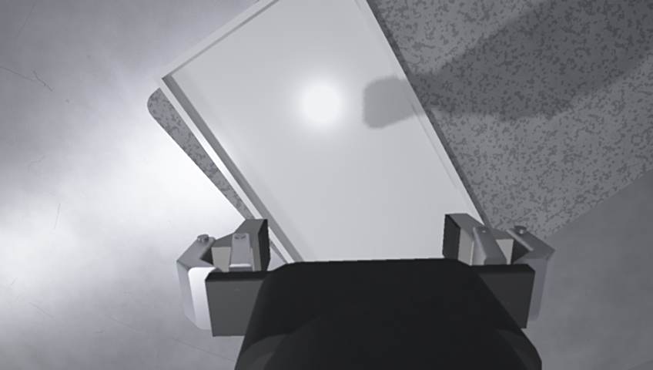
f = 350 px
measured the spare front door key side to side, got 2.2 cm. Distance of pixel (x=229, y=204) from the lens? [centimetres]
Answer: 33.9 cm.
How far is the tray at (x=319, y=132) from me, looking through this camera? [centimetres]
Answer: 31.8 cm.
